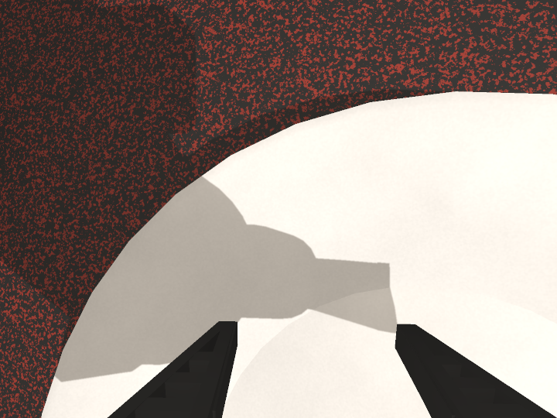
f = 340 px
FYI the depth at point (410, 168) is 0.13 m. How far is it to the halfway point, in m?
0.065 m

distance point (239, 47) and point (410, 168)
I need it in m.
roughly 0.111 m

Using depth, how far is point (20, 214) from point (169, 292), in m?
roughly 0.126 m

